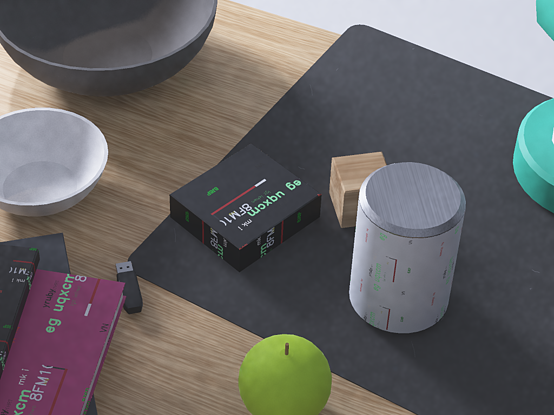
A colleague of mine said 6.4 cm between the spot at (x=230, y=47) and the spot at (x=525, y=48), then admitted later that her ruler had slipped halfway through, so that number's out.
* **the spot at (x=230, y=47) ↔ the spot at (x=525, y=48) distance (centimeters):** 136.2
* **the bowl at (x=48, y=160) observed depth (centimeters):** 111.2
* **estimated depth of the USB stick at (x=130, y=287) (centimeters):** 101
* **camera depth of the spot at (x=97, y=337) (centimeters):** 93.4
